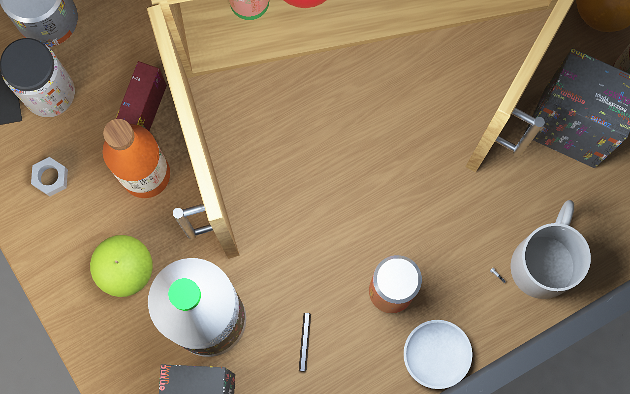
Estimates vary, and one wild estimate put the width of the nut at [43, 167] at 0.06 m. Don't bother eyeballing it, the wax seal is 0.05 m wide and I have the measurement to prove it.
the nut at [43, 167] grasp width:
0.05 m
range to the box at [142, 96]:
1.59 m
